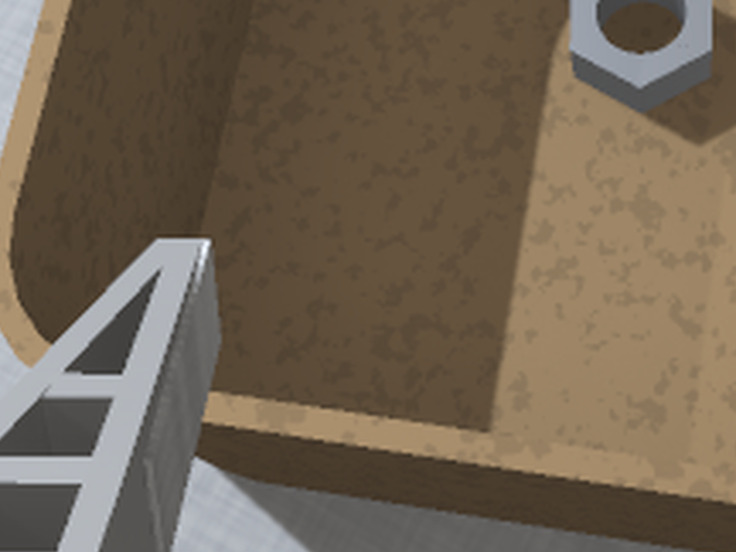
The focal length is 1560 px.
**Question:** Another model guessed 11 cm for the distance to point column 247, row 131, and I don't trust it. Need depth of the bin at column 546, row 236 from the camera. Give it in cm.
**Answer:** 28.6

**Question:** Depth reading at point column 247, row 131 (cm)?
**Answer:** 30.3

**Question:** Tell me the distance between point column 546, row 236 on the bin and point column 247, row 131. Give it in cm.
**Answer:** 6.2

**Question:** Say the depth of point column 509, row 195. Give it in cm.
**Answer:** 28.9

